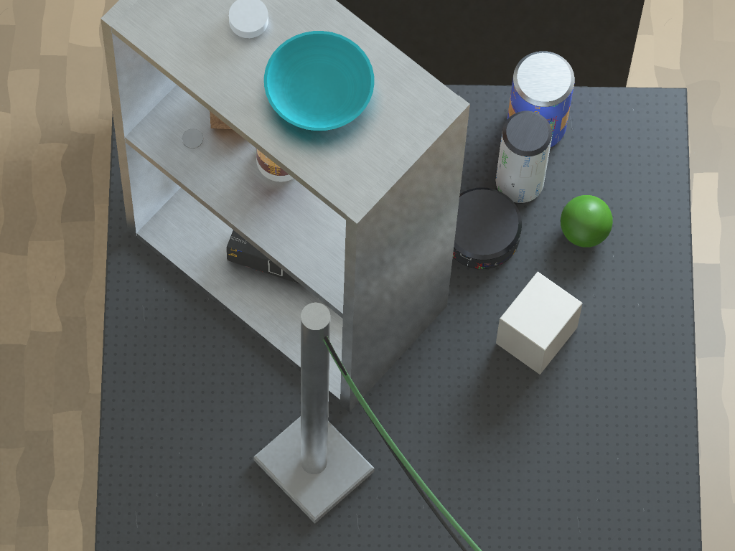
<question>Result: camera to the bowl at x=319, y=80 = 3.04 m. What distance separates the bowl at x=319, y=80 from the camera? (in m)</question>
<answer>3.04 m</answer>
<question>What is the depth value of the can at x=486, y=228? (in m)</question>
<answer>around 3.51 m</answer>
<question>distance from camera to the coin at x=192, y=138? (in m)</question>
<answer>around 3.29 m</answer>
